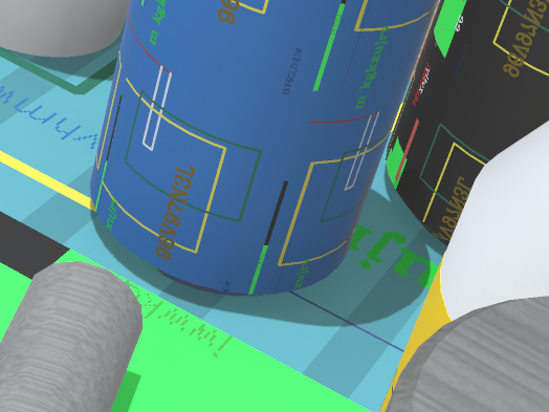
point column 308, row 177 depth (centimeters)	35.2
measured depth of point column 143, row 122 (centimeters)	35.5
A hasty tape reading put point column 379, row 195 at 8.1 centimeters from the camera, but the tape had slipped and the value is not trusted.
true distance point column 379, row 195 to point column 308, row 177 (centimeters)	8
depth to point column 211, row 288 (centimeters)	36.9
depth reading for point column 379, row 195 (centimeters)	42.9
